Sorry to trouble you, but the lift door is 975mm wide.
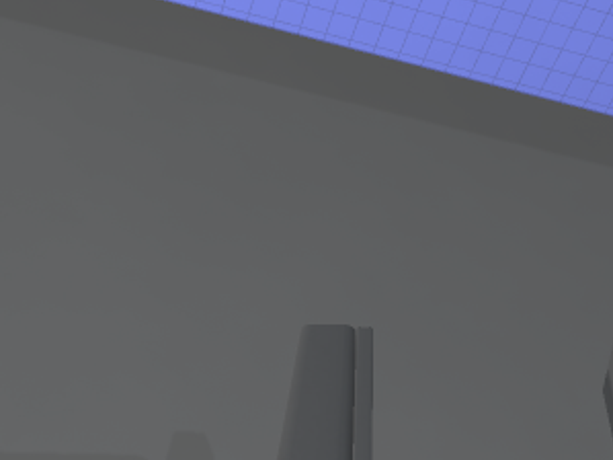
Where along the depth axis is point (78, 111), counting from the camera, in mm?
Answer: 391mm.
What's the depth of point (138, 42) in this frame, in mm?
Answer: 435mm.
